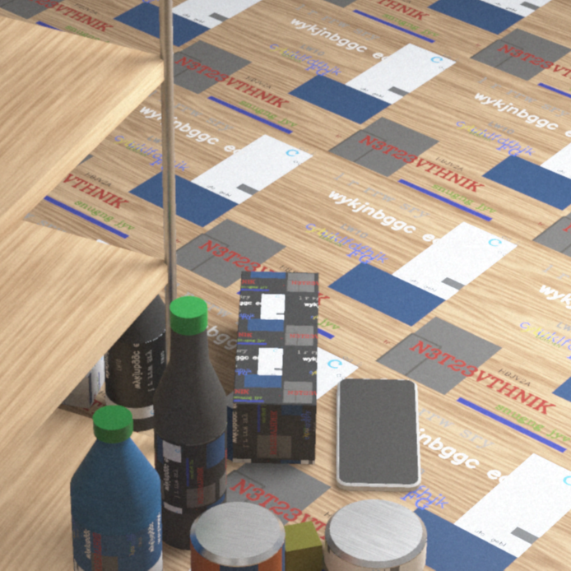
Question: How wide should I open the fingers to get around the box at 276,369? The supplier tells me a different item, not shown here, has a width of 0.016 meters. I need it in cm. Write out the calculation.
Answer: Depth ≈ 202.8 cm
Endpoints: (235, 366), (316, 368)
Size in the image = √((316 - 235)² + (368 - 366)²) = 81 px
Focal length ≈ 2290 px
Physical size = depth × size in the image / focal length = 202.8 × 81 / 2290 = 7.2 cm
